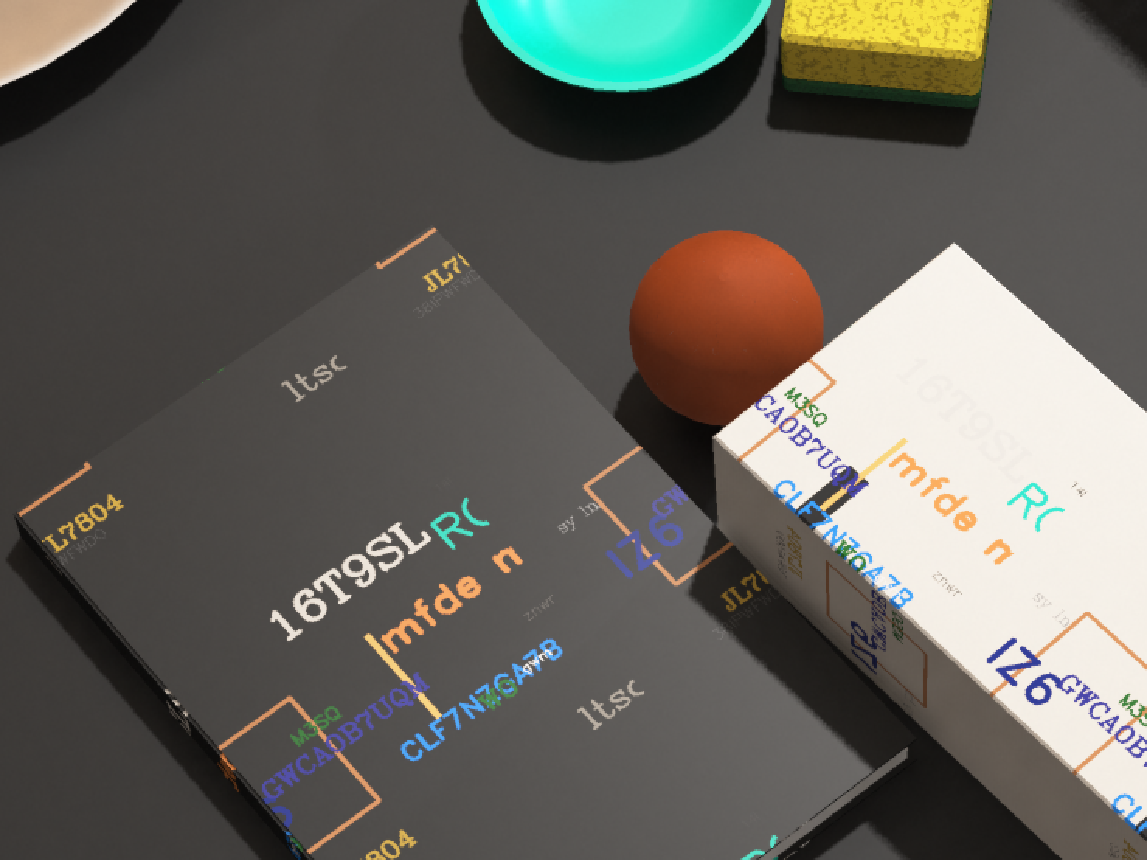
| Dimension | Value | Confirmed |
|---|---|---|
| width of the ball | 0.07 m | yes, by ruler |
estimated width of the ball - 0.07 m
